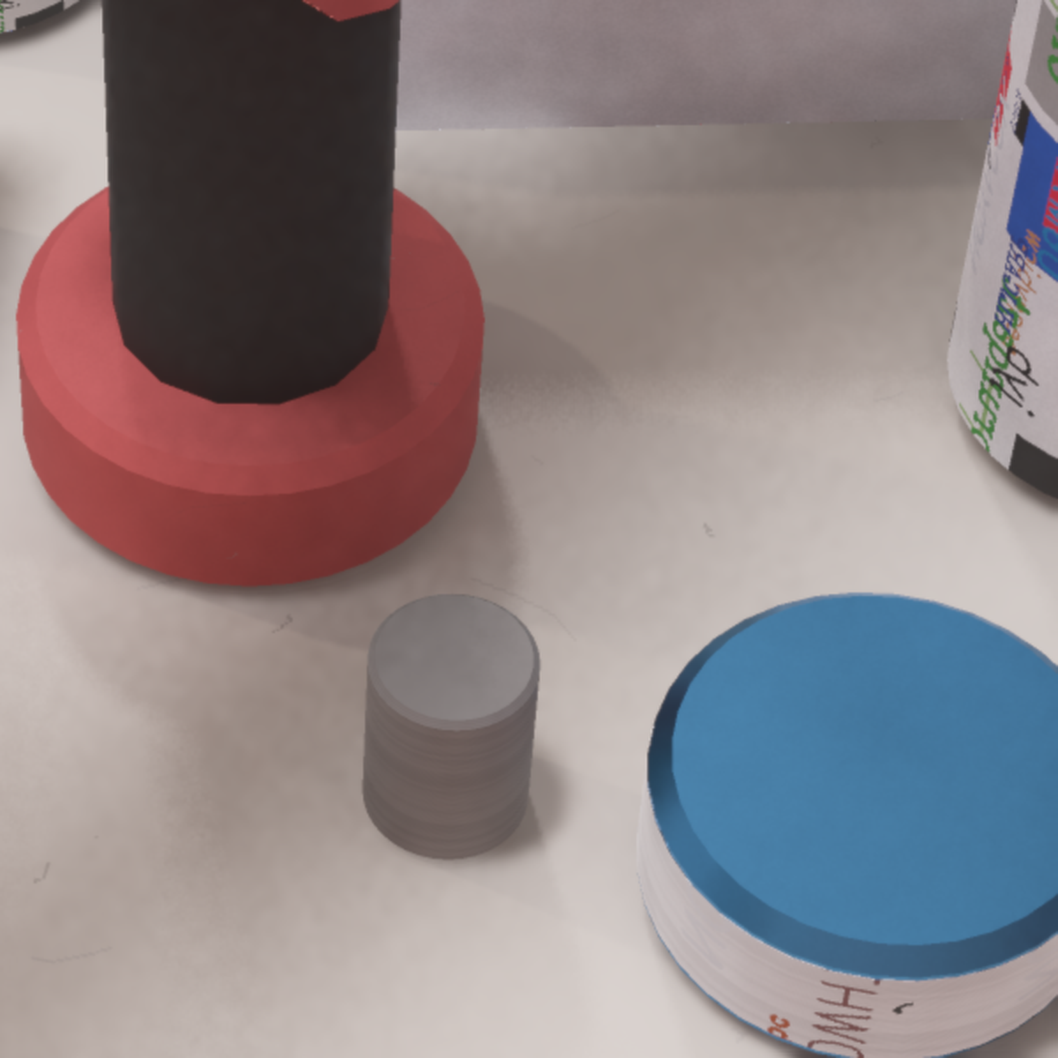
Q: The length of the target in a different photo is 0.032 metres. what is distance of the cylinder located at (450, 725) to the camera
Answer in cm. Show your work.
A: Physical size ≈ 5.0 cm
Edges: (445, 858), (456, 595)
Size in the image = √((456 − 445)² + (858 − 595)²) = 263 px
Focal length ≈ 4080 px
Distance from the camera = focal length × physical size ÷ size in the image = 4080 × 5.0 ÷ 263 = 77.6 cm
